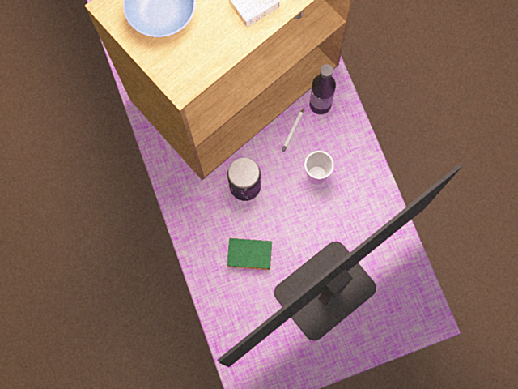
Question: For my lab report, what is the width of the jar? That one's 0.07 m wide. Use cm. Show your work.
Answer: Actual size ≈ 7.0 cm (from the question)
So the width is 7.0 cm.
